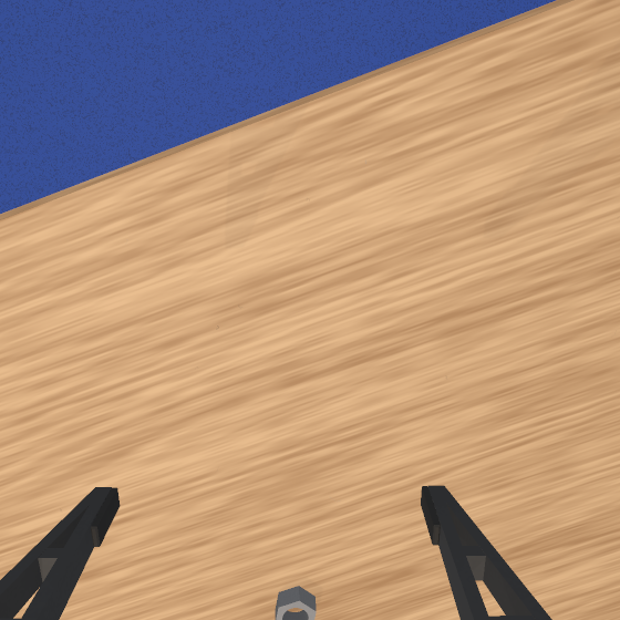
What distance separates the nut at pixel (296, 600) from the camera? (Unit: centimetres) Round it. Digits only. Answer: 23
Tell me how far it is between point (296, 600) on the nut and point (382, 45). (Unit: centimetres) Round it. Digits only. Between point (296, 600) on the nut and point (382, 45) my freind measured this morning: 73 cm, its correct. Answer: 73
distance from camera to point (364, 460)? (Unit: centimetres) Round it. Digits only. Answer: 23
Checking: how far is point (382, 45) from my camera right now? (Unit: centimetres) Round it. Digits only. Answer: 77
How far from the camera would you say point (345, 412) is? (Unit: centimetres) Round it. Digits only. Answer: 22
